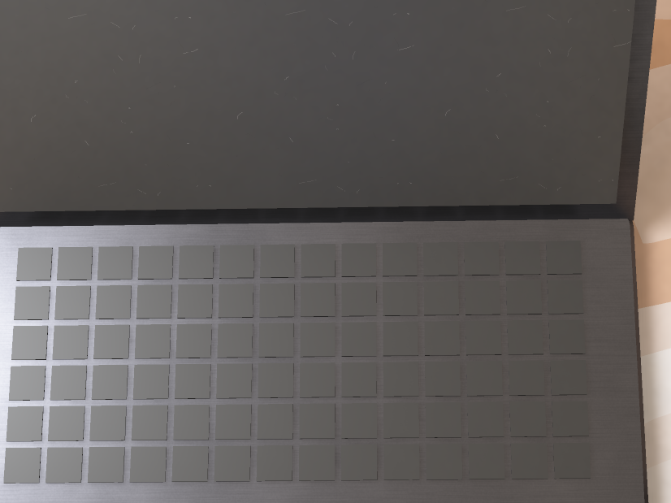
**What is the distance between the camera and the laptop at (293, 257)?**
30.2 inches from the camera.

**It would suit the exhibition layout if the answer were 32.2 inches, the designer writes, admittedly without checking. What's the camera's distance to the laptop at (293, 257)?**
30.2 inches or so.

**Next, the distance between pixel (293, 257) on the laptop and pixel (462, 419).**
Close to 4.3 inches.

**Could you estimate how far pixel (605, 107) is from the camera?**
28.4 inches, roughly.

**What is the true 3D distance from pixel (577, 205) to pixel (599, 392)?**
It comes to 3.4 inches.

